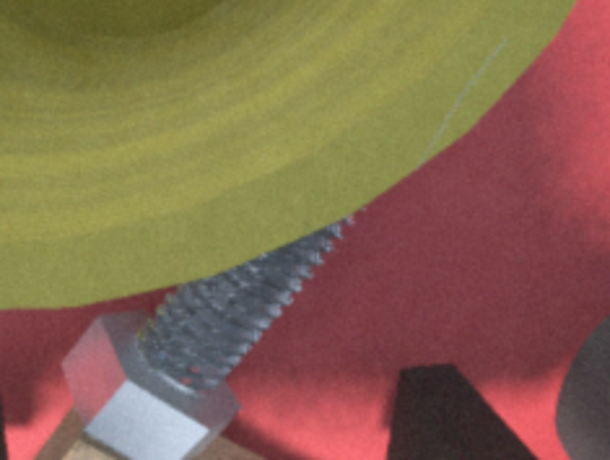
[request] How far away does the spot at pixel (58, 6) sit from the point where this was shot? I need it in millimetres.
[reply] 85 millimeters.
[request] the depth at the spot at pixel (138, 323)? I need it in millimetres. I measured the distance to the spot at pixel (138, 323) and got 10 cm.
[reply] 100 millimeters.
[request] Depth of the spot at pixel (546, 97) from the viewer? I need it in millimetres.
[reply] 108 millimeters.
